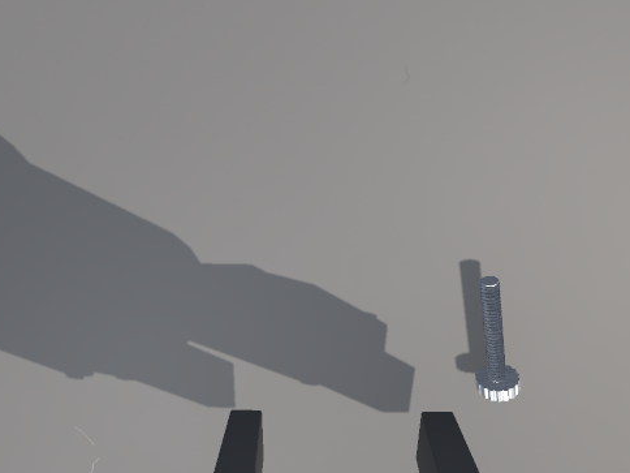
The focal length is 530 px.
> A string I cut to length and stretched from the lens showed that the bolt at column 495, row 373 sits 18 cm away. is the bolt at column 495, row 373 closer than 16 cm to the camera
no
